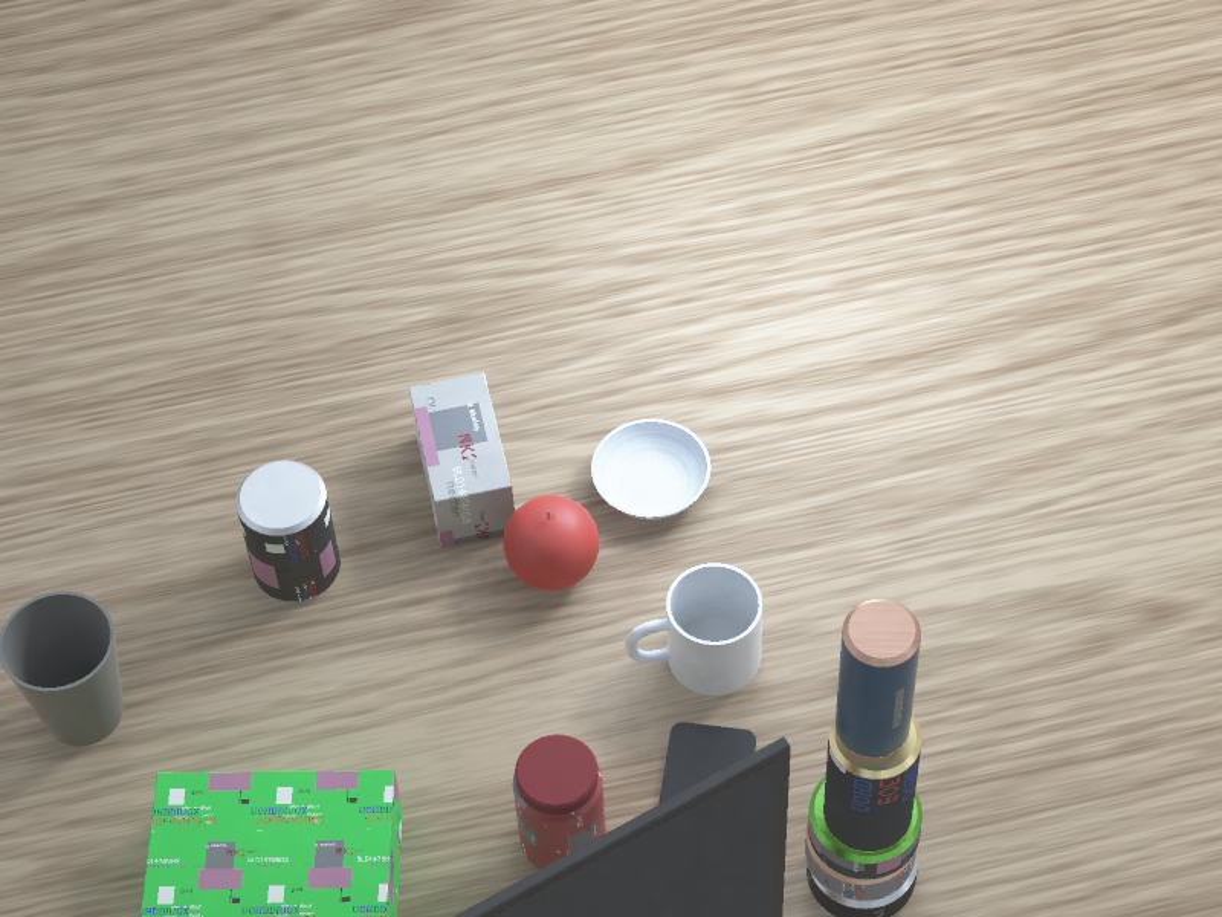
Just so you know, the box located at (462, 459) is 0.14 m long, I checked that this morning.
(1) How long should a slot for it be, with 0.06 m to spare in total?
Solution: It works out to 0.2 m.
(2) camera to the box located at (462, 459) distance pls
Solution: The camera sees the box located at (462, 459) at a depth of 2.23 m.
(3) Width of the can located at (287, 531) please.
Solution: The width across the can located at (287, 531) works out to 0.07 m.
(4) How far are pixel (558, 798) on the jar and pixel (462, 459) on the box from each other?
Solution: Pixel (558, 798) on the jar and pixel (462, 459) on the box are 0.36 m apart.
